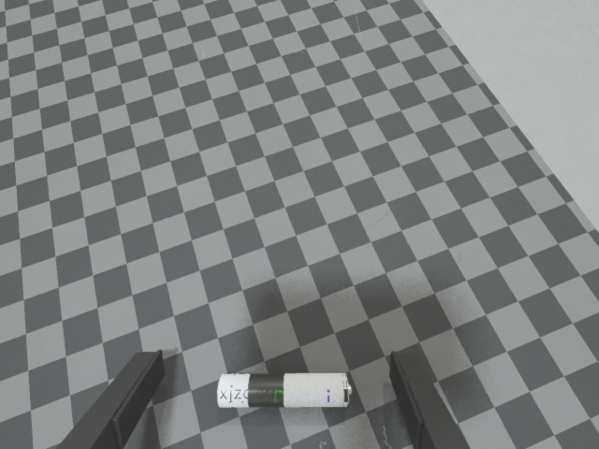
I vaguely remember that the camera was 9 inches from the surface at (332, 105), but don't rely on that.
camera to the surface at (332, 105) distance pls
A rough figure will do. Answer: ~7 inches
